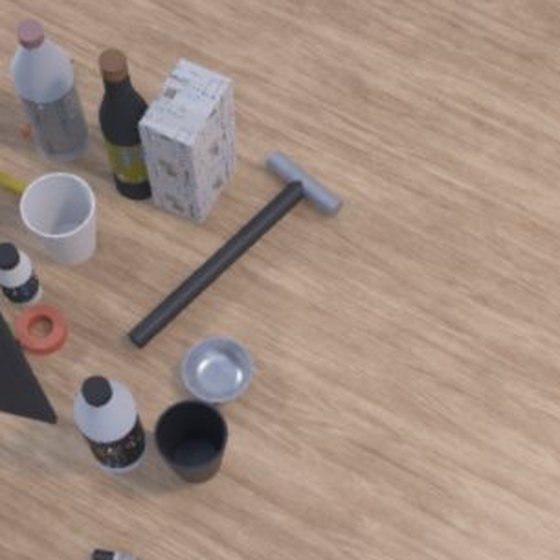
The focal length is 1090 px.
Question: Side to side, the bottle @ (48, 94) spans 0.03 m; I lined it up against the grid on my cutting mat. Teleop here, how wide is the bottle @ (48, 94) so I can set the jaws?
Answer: 0.03 m

